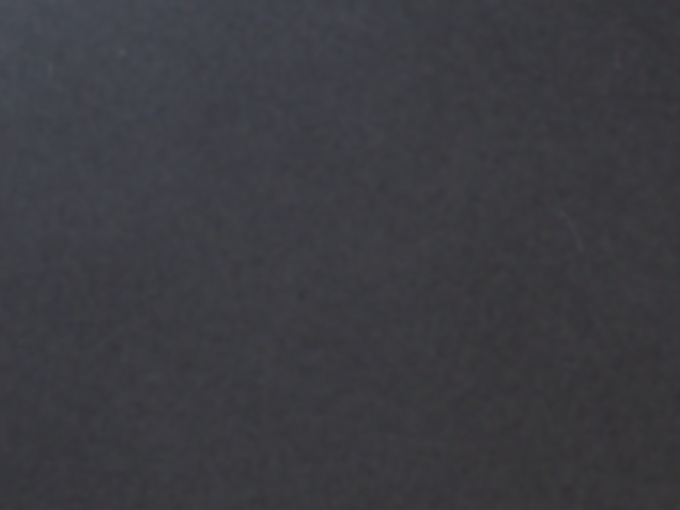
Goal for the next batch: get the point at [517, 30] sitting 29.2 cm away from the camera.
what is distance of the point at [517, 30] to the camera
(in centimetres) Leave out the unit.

25.9

